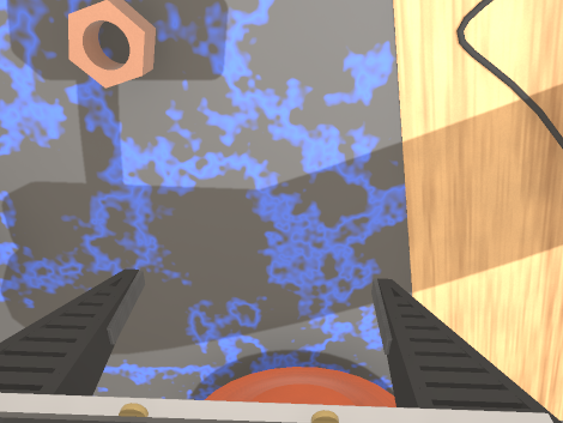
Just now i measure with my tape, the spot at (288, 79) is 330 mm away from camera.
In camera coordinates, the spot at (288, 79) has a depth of 330 mm.
